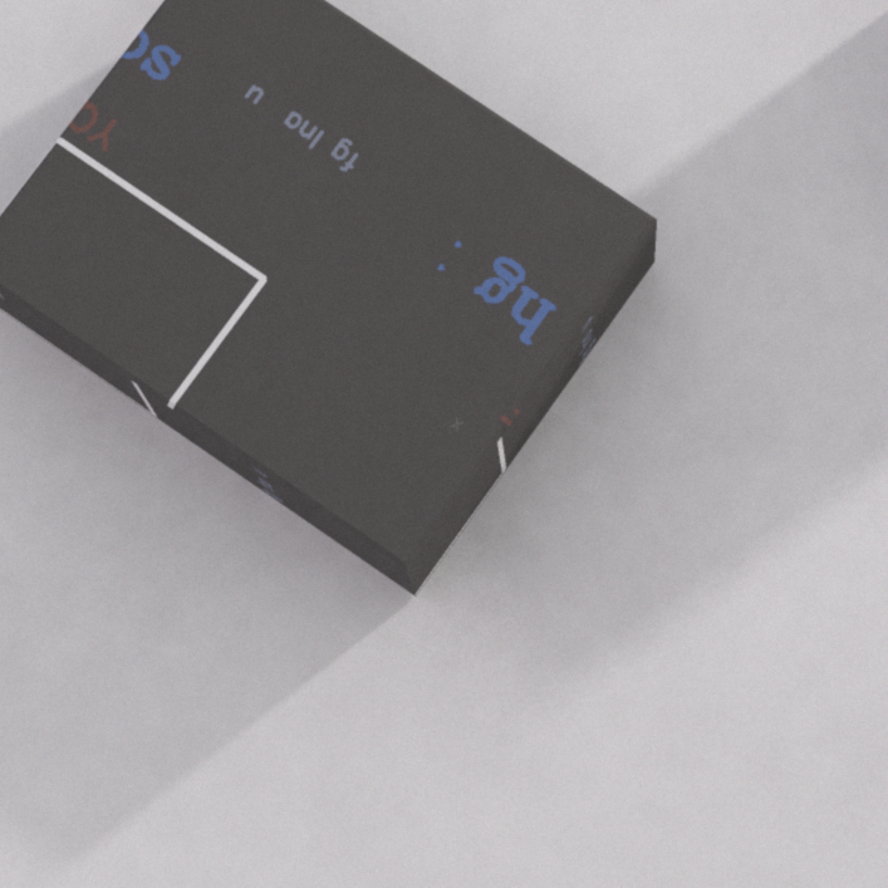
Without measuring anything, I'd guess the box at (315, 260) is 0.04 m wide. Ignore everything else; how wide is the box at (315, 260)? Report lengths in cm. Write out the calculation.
Depth ≈ 49.9 cm
Endpoints: (89, 99), (545, 414)
Span in the image = √((545 − 89)² + (414 − 99)²) = 554 px
Focal length ≈ 3060 px
Actual span = depth × span in the image / focal length = 49.9 × 554 / 3060 = 9.0 cm
